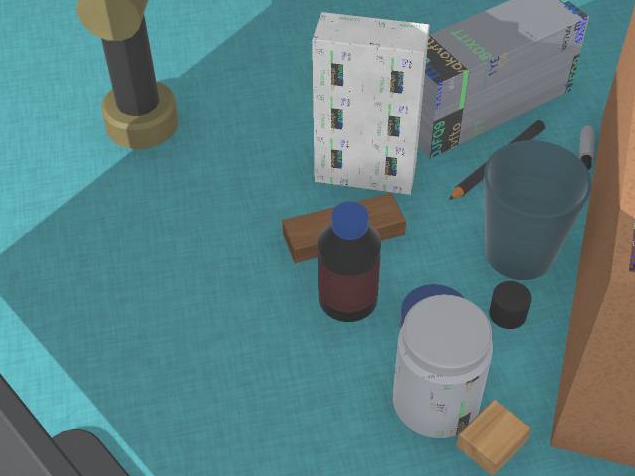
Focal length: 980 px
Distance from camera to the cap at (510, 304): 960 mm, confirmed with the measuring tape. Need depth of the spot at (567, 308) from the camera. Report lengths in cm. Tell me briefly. Seen from the camera, the spot at (567, 308) lies at a depth of 99.3 cm.
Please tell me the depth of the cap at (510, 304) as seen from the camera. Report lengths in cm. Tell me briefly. The distance from the camera to the cap at (510, 304) is 96 cm.
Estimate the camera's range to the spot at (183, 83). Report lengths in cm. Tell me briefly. The camera is separated from the spot at (183, 83) by 121.6 cm.
